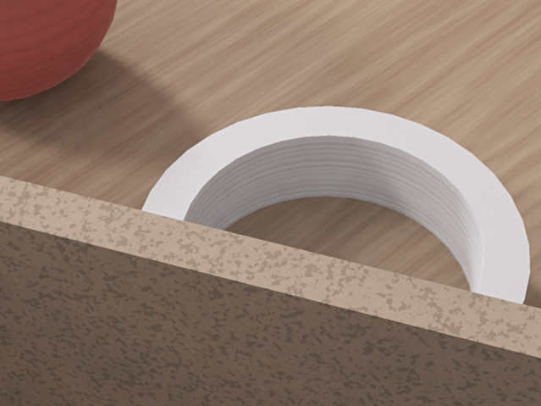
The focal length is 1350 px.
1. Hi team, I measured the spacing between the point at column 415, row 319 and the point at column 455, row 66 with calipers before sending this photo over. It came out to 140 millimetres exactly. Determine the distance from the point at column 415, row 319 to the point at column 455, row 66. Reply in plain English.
The segment joining the point at column 415, row 319 and the point at column 455, row 66 has a length of 140 millimetres.
